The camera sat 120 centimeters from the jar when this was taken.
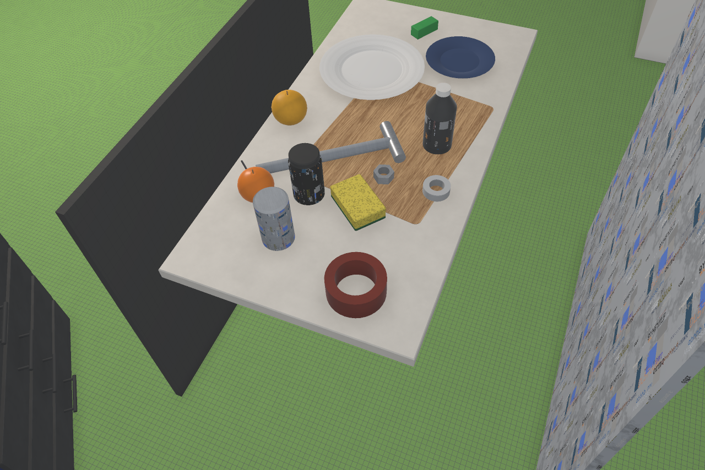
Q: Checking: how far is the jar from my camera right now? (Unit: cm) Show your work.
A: Distance ≈ 120.0 cm (from the question)
No estimate is needed, so the answer is 120.0 cm.
